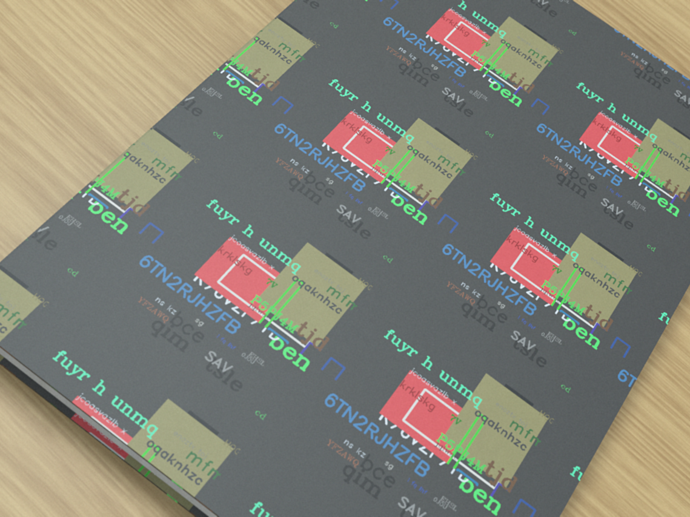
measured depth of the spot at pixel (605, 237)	34 centimeters
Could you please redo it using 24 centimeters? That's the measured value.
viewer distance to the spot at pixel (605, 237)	24 centimeters
